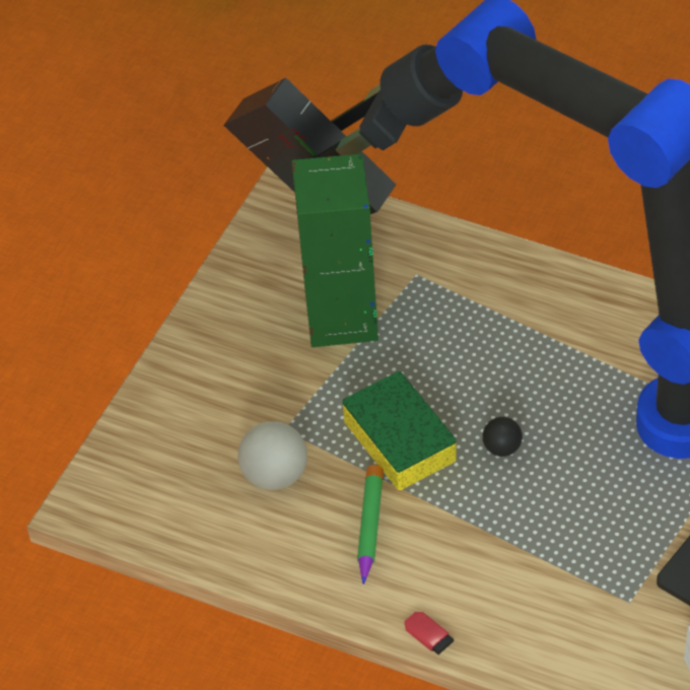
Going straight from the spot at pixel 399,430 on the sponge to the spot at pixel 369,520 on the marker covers 0.1 metres.
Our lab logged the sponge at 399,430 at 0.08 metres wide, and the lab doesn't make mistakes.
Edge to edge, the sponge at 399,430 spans 0.08 metres.
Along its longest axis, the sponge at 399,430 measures 0.12 metres.
